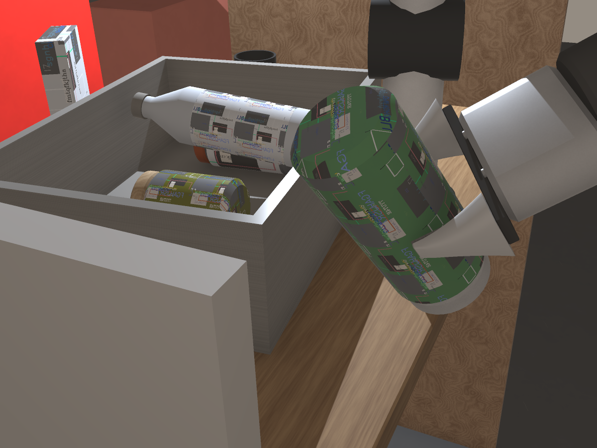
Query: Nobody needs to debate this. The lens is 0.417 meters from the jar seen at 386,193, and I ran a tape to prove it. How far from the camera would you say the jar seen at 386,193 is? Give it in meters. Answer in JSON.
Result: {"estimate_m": 0.417}
